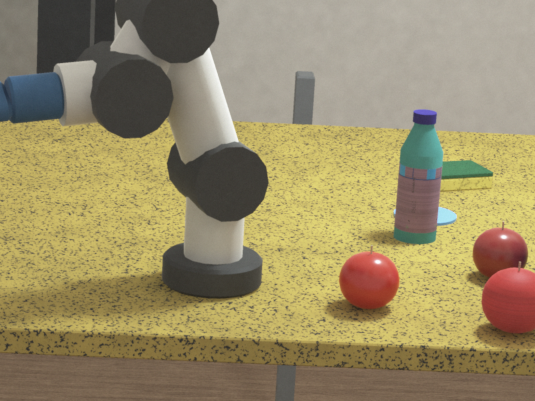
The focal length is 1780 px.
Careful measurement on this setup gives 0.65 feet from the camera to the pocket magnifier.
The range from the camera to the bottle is 7.5 feet.
